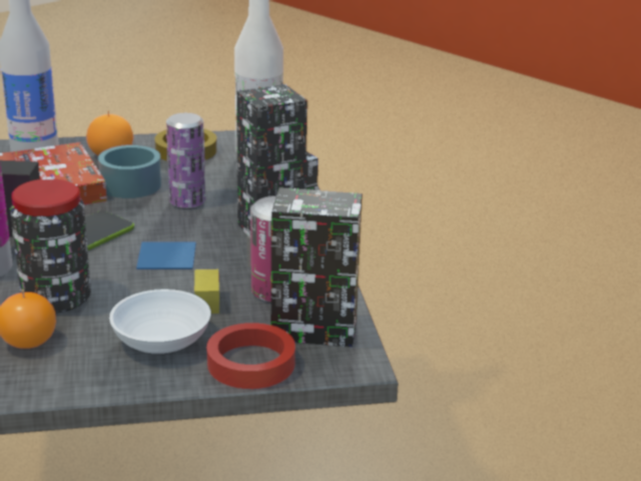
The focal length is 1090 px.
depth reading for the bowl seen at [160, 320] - 132cm
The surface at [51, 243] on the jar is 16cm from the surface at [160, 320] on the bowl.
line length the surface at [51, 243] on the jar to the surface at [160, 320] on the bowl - 16cm
